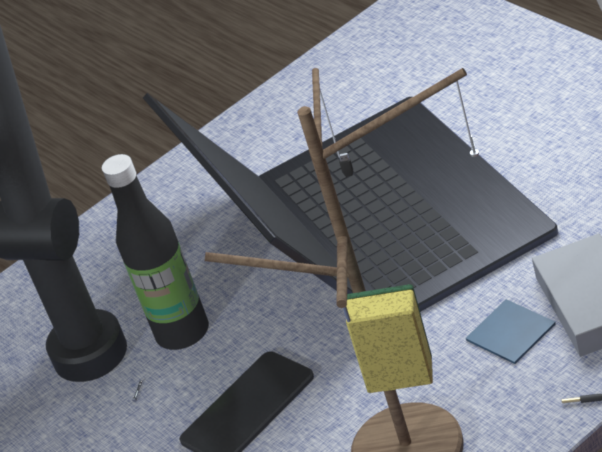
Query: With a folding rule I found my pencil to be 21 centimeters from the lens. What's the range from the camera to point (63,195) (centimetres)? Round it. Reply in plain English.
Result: Point (63,195) sits about 362 centimeters away.
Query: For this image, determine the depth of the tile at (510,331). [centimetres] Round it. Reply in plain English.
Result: Maybe 192 centimeters.
